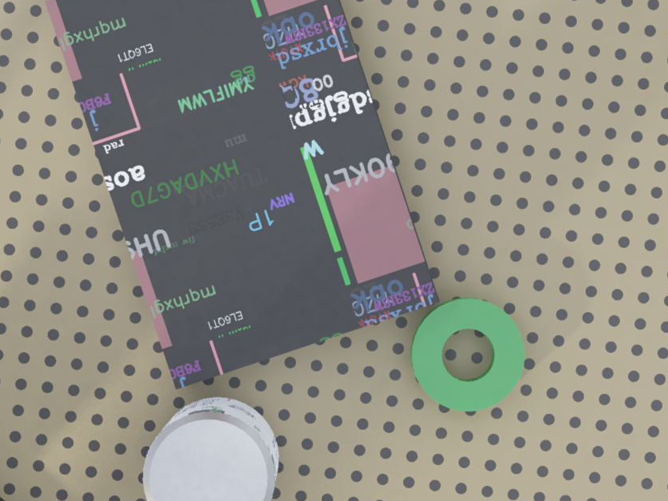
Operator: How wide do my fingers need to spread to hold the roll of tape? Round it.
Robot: 0.07 metres
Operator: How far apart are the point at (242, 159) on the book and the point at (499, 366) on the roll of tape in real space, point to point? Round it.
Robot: 0.2 metres
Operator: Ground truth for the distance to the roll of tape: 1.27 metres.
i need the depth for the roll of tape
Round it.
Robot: 1.27 metres
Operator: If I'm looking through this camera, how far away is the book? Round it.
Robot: 1.25 metres
